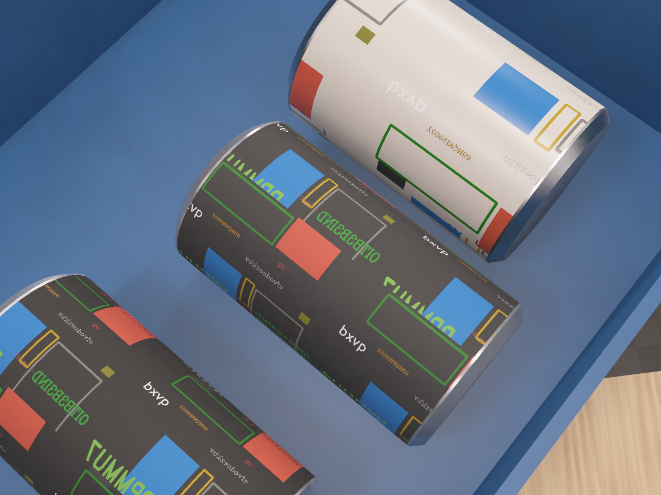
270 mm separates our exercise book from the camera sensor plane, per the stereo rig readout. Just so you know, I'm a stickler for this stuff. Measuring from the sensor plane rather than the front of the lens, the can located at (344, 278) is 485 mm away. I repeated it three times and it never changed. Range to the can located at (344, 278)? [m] 0.485
